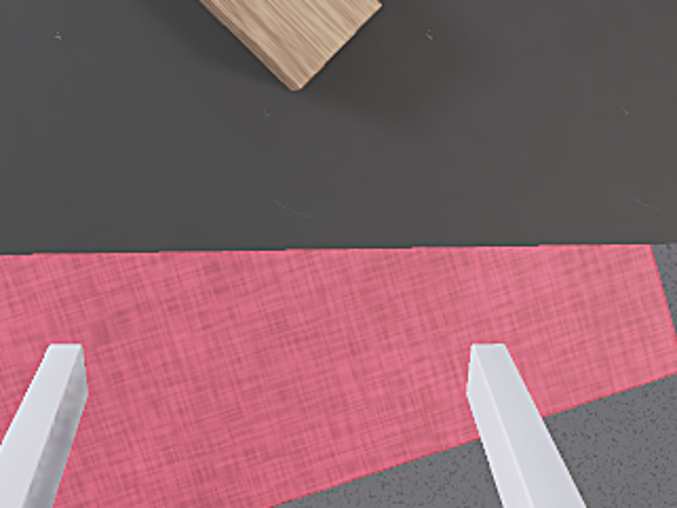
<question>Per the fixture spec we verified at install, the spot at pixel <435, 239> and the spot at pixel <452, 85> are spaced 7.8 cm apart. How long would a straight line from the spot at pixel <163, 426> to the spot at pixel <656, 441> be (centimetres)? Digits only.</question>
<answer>137.7</answer>
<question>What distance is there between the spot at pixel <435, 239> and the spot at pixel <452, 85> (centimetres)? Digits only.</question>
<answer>7.8</answer>
